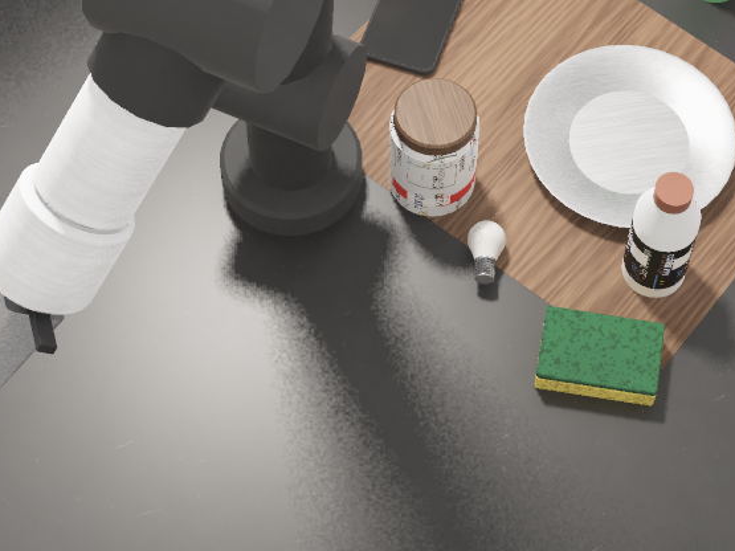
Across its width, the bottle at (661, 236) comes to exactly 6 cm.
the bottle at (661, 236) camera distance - 182 cm
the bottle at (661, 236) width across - 6 cm
